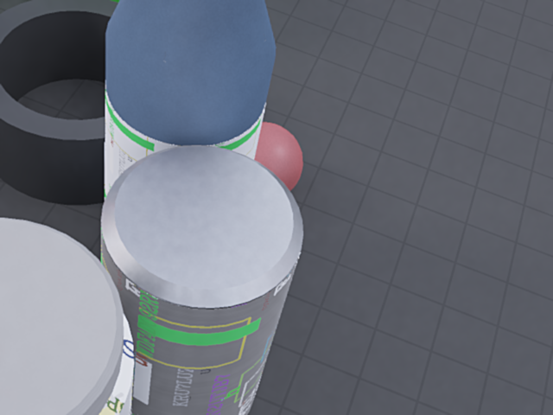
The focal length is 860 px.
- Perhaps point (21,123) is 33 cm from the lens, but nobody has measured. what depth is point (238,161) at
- 29.4 cm
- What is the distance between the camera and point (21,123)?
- 38.5 cm
